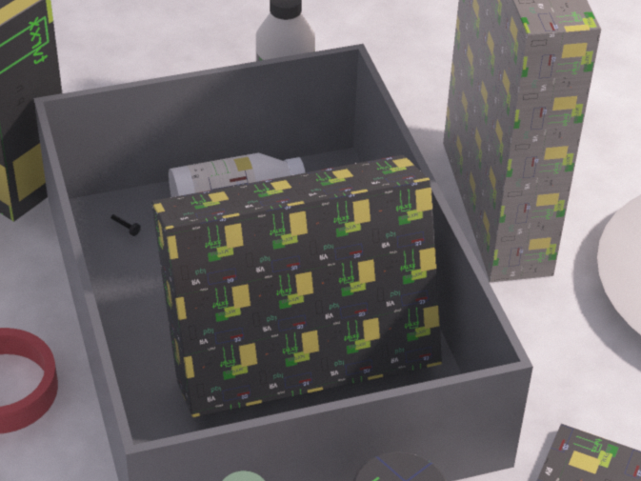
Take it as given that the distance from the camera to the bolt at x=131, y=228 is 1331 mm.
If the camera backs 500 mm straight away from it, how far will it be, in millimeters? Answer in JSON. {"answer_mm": 1831}
